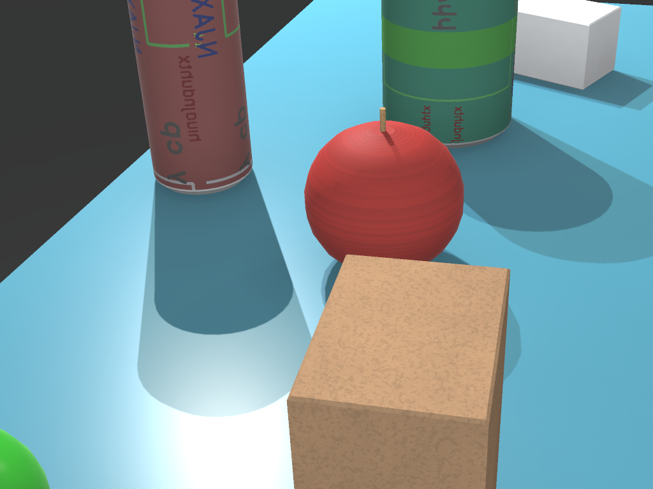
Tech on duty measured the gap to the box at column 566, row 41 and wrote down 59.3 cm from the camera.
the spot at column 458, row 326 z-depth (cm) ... 24.4
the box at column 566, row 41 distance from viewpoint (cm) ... 59.3
